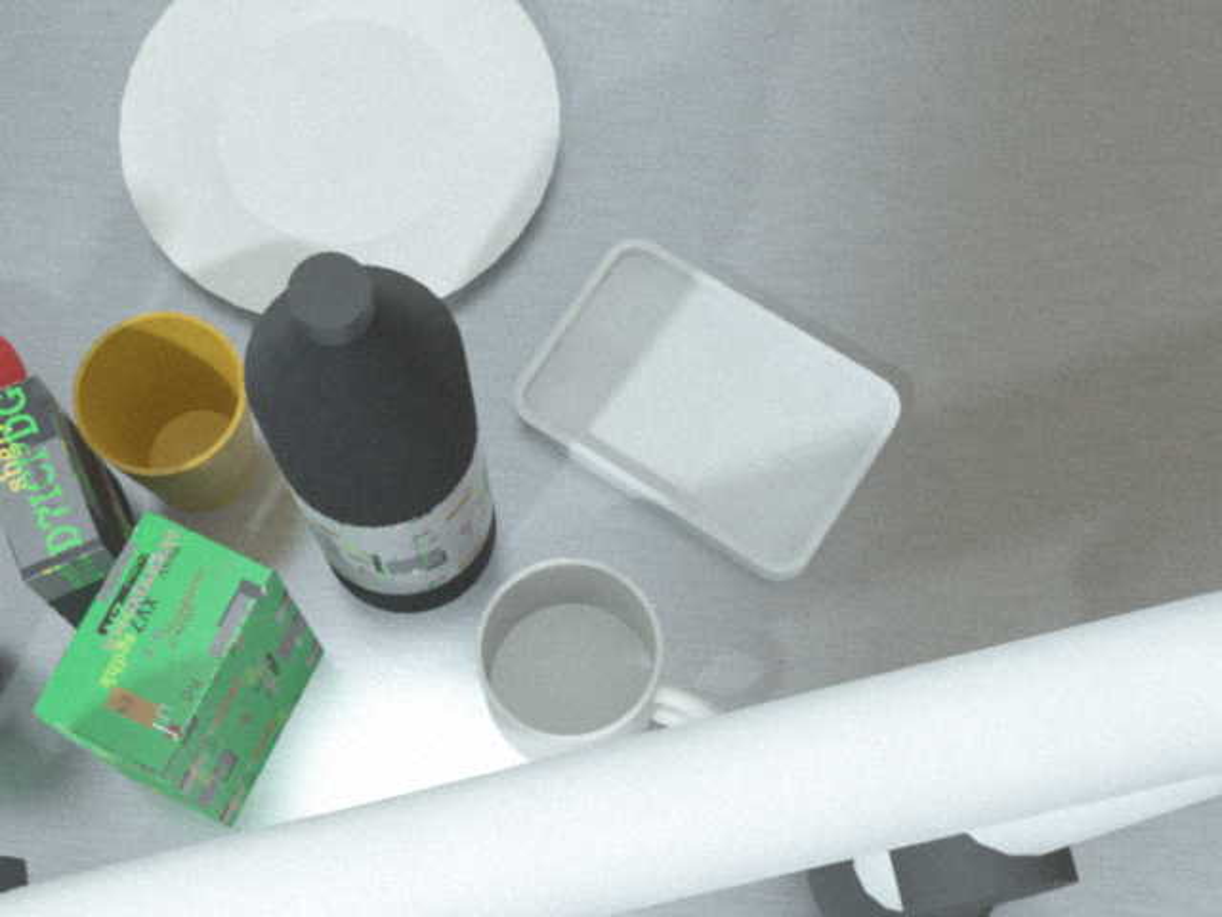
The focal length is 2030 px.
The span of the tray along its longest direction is 6.8 in.
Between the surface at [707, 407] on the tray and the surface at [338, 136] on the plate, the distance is 9.8 in.
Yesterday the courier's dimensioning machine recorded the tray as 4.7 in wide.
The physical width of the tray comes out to 4.7 in.
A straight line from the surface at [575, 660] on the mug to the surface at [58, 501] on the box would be 10.6 in long.
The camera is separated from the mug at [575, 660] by 39 in.
